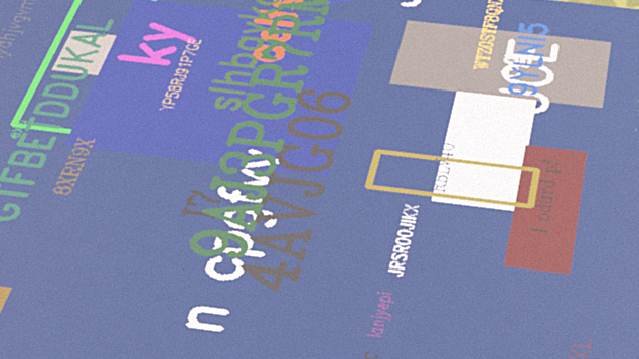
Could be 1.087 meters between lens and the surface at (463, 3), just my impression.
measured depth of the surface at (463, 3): 0.293 meters
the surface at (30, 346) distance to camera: 0.234 meters
